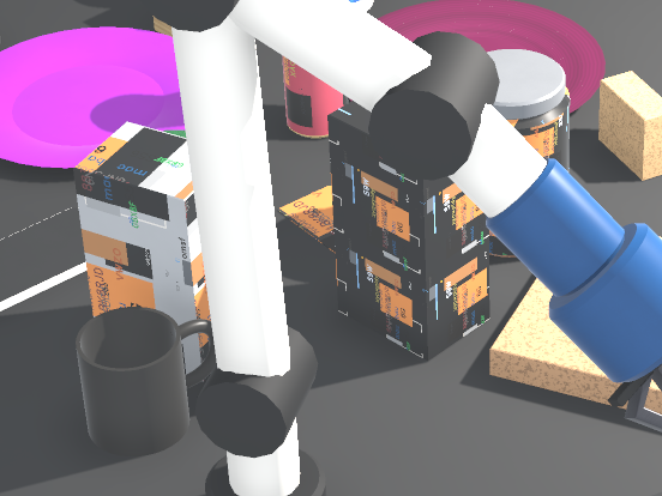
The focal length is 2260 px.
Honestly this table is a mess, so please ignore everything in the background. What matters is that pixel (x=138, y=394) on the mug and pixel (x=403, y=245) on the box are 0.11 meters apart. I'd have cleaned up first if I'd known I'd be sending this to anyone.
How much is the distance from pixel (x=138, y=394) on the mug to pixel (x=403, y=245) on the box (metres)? It comes to 0.11m.
